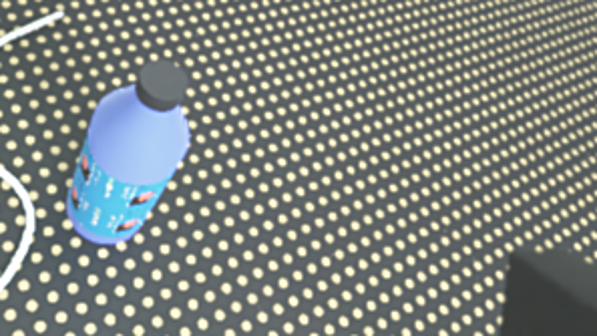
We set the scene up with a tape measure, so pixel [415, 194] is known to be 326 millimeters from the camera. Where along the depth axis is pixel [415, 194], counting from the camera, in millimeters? 326 millimeters
